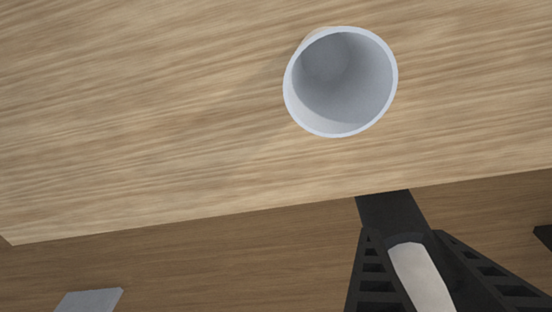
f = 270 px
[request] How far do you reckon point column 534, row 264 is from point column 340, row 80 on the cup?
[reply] approx. 168.7cm
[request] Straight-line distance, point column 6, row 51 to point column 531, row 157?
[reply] approx. 56.5cm
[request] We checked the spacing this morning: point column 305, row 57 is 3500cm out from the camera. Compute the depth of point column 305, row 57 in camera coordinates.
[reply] About 25.3cm, going by the photo. Is 3500cm a typo?
